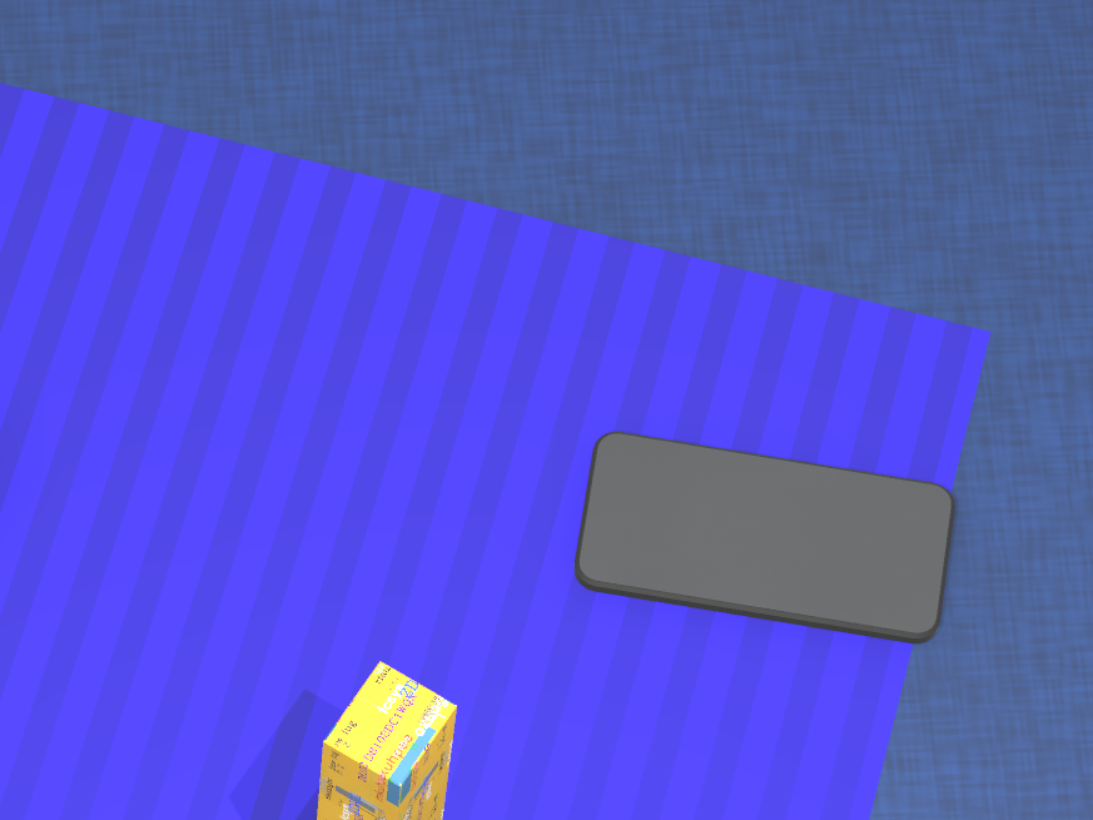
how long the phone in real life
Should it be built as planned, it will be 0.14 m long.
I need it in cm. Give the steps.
Depth ≈ 245.9 cm
Edges: (583, 507), (946, 567)
Span in the image = √((946 − 583)² + (567 − 507)²) = 368 px
Focal length ≈ 5640 px
True span = depth × span in the image / focal length = 245.9 × 368 / 5640 = 16.0 cm
